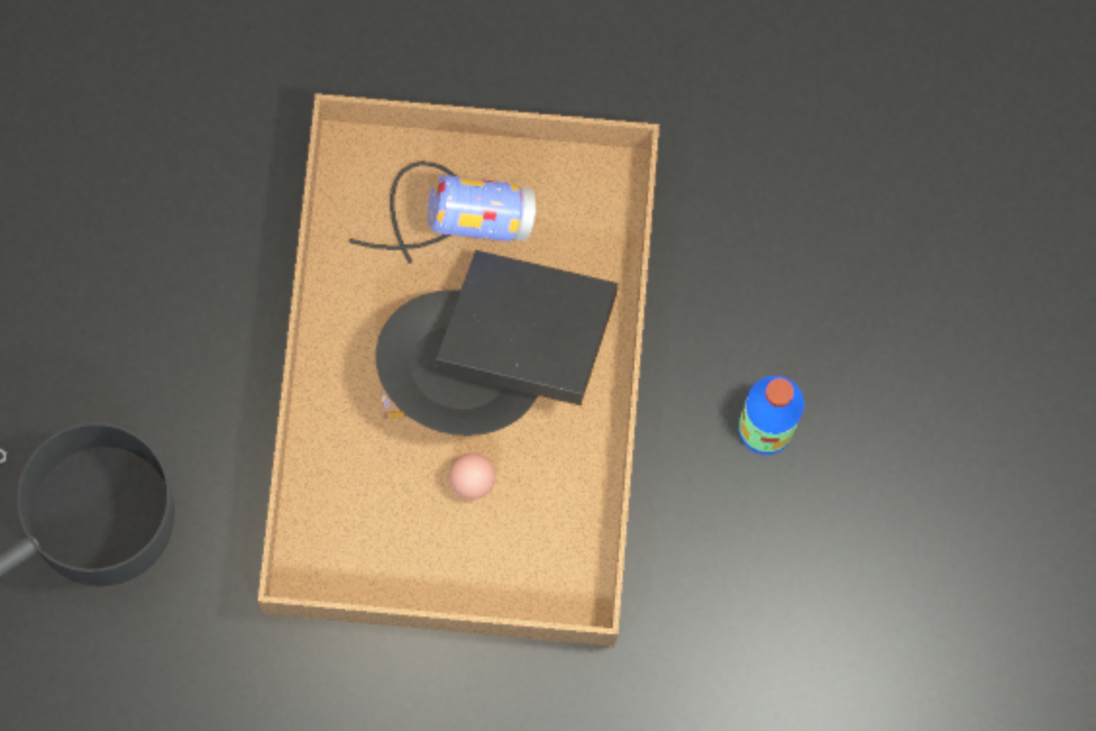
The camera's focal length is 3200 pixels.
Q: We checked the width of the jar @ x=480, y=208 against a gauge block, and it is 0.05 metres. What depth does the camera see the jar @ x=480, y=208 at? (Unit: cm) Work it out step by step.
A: Real size = 5.0 cm, as given
Opposite edges: (477, 238), (485, 180)
Apparent size = √((485 − 477)² + (238 − 180)²) = 59 px
Depth = focal length × real size ÷ apparent size = 3200 × 5.0 ÷ 59 = 271.2 cm
